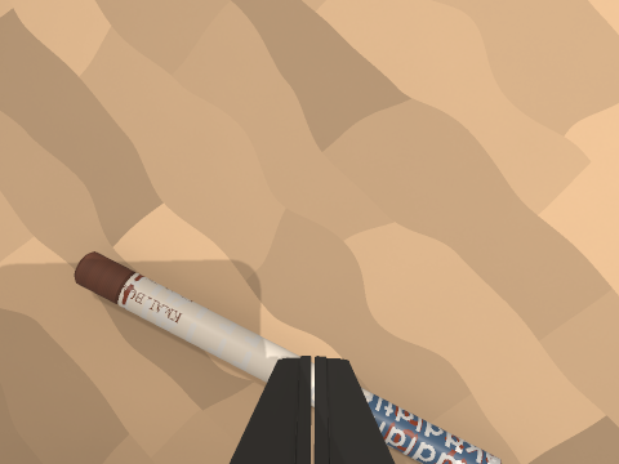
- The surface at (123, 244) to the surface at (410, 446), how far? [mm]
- Somewhere around 94 mm.
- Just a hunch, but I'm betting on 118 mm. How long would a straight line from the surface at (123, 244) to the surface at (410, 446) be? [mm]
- Estimated: 94 mm.
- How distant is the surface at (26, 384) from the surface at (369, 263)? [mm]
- Somewhere around 108 mm.
